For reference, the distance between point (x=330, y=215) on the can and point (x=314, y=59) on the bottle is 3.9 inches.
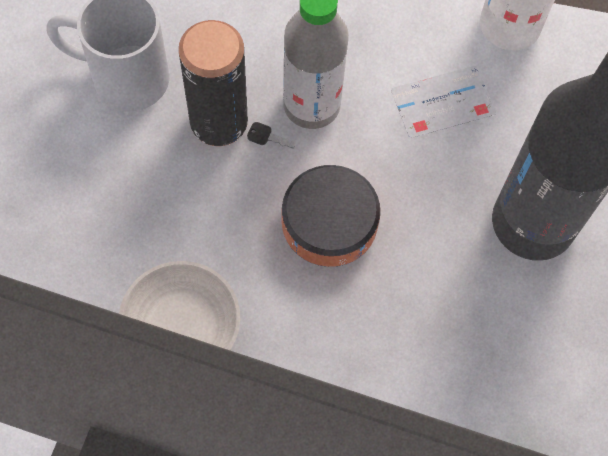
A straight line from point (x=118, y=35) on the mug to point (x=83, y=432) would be 13.3 inches long.
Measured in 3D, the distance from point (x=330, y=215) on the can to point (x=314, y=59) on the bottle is 3.9 inches.
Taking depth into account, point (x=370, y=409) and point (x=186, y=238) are 17 inches apart.
